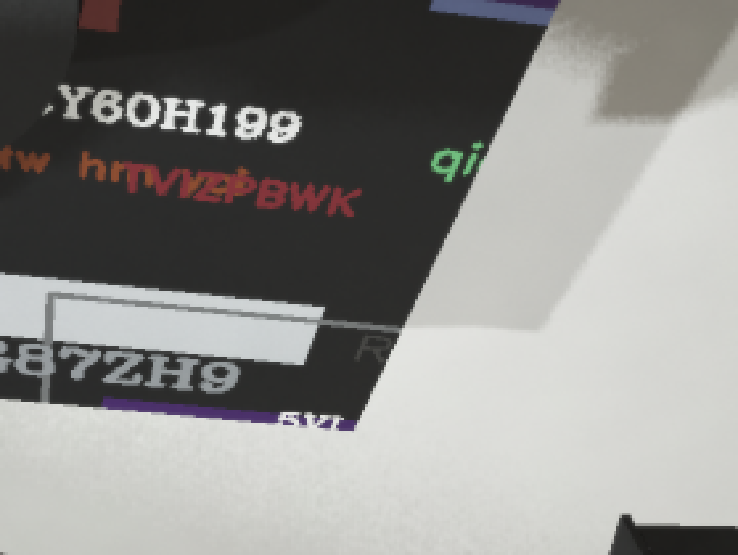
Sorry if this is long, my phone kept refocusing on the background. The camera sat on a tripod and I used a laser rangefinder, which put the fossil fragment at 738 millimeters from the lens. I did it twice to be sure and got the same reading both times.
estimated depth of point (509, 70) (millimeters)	127
